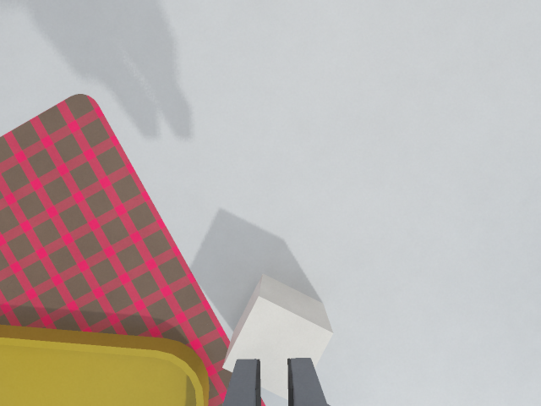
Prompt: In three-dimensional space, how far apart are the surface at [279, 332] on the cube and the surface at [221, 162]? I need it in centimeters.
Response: 12.9 cm

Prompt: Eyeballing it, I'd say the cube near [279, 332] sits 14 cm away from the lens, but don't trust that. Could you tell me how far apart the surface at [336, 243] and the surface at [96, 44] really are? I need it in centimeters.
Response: 23.5 cm

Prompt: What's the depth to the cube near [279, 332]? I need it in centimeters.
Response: 22.2 cm

